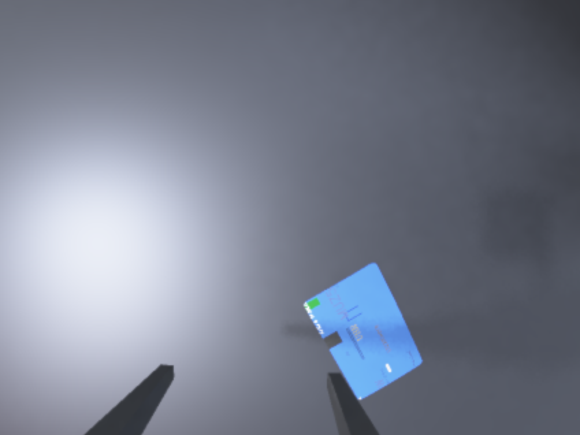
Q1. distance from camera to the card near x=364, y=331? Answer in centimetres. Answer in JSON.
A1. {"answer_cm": 19.7}

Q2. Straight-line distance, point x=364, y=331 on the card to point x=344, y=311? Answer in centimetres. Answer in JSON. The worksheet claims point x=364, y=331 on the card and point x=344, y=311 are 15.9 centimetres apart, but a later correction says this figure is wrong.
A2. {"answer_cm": 2.1}

